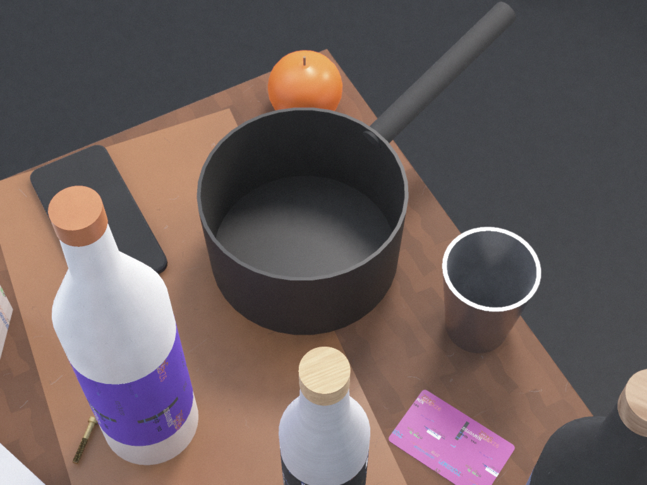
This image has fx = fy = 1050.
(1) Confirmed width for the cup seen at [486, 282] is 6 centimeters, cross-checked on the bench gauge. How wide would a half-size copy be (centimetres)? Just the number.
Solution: 3
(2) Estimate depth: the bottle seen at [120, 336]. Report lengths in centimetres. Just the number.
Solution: 55
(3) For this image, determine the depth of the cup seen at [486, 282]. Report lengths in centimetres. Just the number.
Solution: 74
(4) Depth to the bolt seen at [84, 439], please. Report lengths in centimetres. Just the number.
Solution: 70
